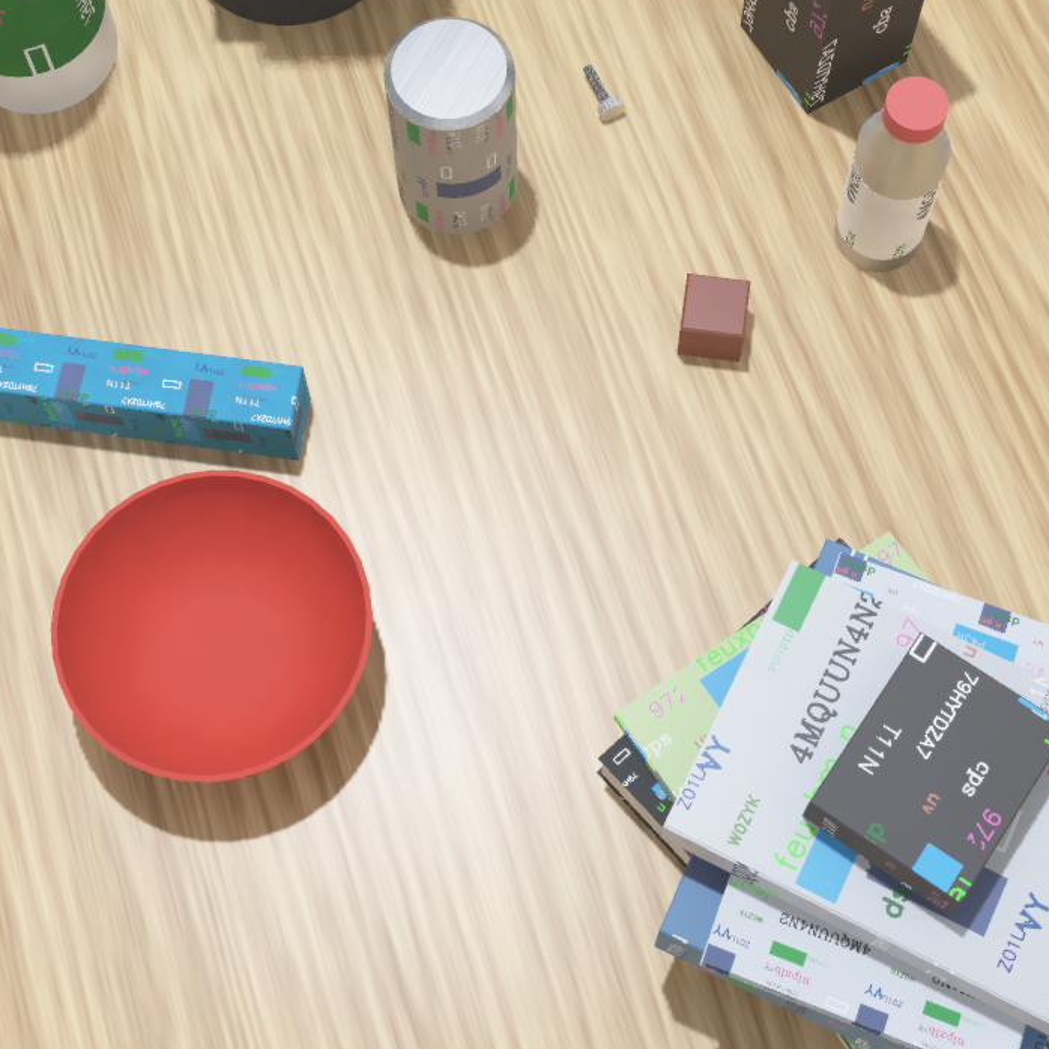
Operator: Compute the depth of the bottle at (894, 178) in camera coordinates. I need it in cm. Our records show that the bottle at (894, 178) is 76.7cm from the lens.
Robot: 76.7 cm
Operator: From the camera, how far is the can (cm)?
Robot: ~76.9 cm
